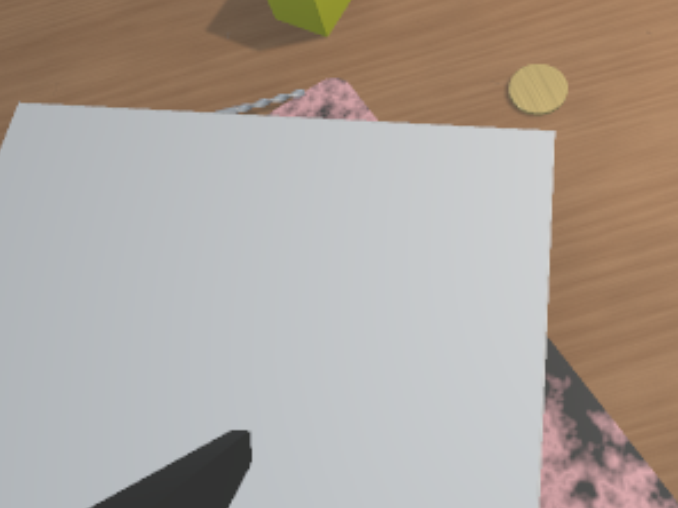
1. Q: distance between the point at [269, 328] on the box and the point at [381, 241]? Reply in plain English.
The 3D distance between the point at [269, 328] on the box and the point at [381, 241] comes to 39 millimeters.
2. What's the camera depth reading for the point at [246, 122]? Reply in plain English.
The point at [246, 122] sits 184 millimeters from the camera.
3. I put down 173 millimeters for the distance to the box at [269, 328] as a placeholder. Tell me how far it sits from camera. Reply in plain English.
The range from the camera to the box at [269, 328] is 159 millimeters.
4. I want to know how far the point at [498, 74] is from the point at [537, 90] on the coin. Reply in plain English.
Measured point to point, the point at [537, 90] on the coin and the point at [498, 74] are 18 millimeters apart.
